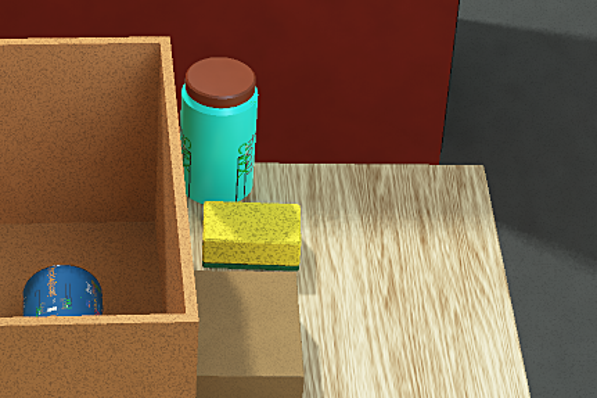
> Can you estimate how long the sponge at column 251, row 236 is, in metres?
Approx. 0.09 meters
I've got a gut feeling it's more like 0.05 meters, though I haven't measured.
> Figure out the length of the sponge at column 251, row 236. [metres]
Approx. 0.09 meters
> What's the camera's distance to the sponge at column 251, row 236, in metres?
Approx. 2.22 meters
